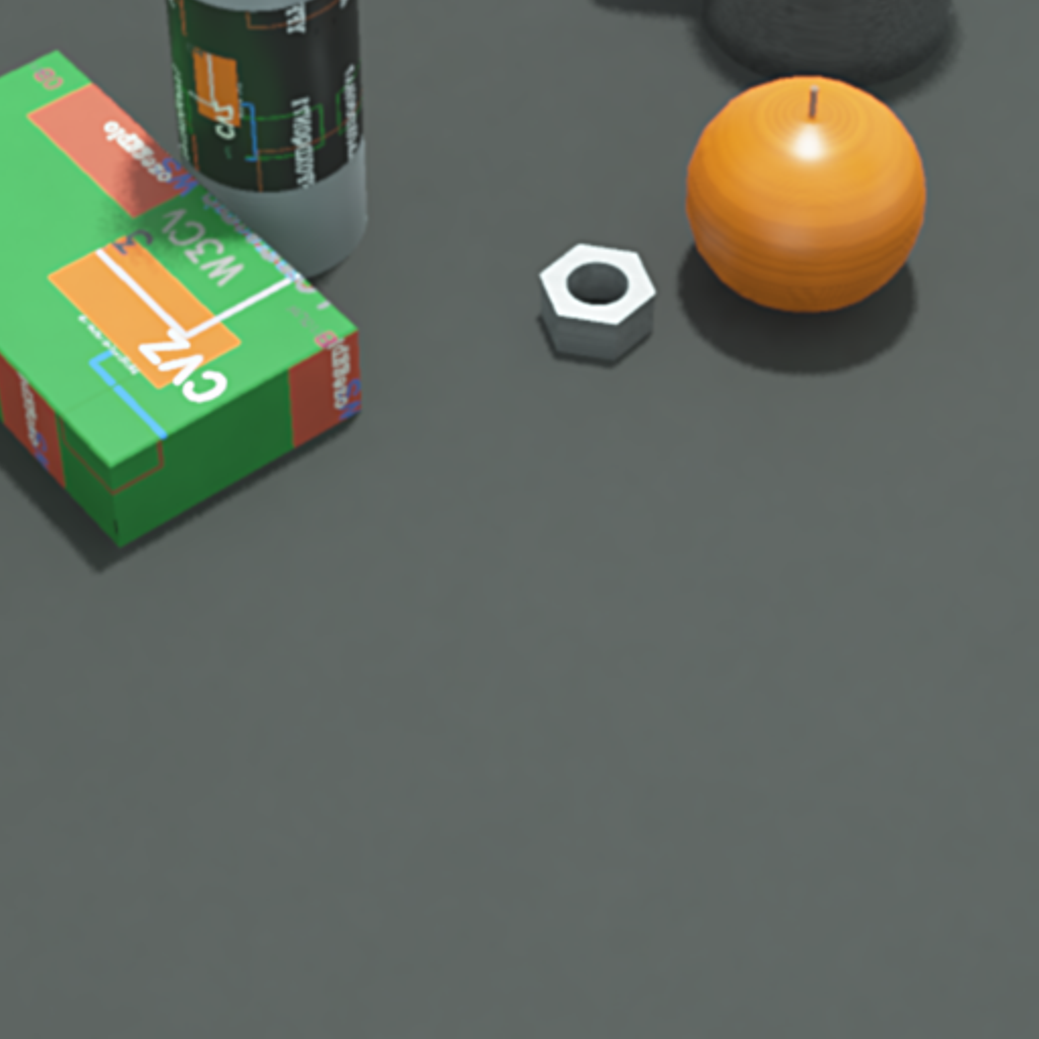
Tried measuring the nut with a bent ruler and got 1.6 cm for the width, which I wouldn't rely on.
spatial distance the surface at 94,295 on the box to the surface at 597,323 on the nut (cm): 15.8
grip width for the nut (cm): 3.5
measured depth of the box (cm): 96.8
